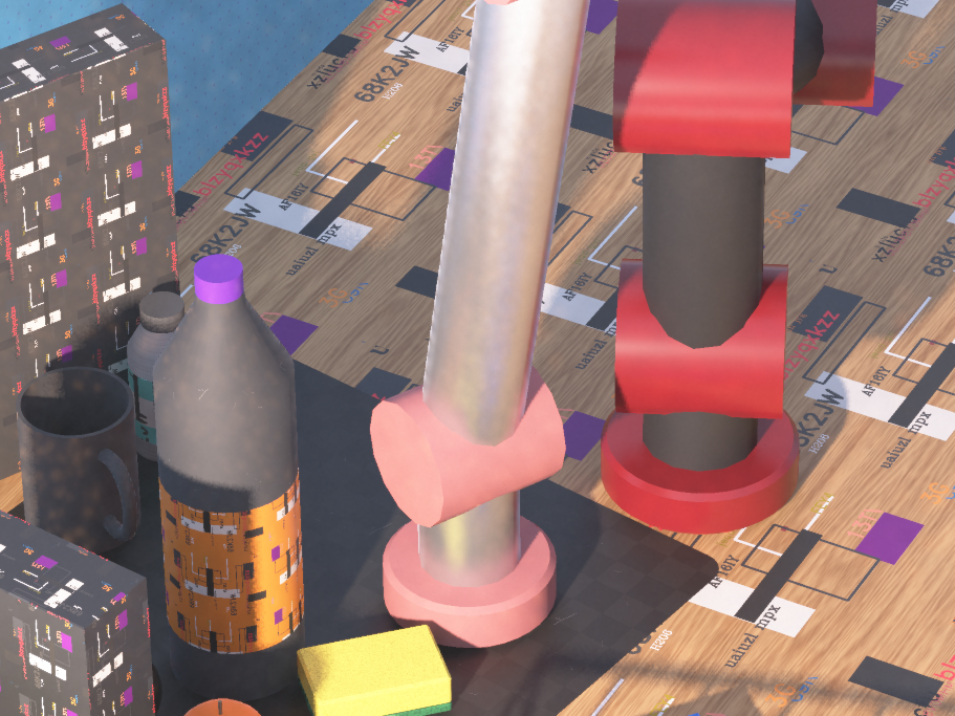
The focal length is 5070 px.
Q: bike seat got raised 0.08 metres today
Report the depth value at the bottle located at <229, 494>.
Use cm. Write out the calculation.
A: Actual size ≈ 8.7 cm
Endpoints: (159, 480), (298, 474)
Apparent size = √((298 - 159)² + (480 - 474)²) = 139 px
Distance from the camera = focal length · actual size / apparent size = 5070 · 8.7 / 139 = 317.3 cm
